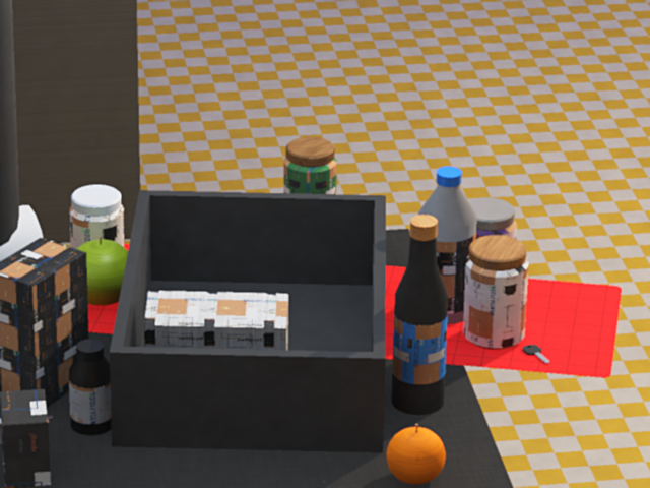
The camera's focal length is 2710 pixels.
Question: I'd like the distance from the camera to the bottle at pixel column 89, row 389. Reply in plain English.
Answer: The camera is 2.99 m from the bottle at pixel column 89, row 389.

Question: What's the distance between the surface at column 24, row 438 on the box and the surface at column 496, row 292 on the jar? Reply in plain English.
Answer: Looks like 0.6 m.

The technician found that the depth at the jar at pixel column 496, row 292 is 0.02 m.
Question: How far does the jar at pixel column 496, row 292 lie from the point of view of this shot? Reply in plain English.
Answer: It looks closer to 3.16 m, so I'd double-check that 0.02 m.

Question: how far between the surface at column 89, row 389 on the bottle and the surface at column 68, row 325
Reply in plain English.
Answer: Estimated: 0.1 m.

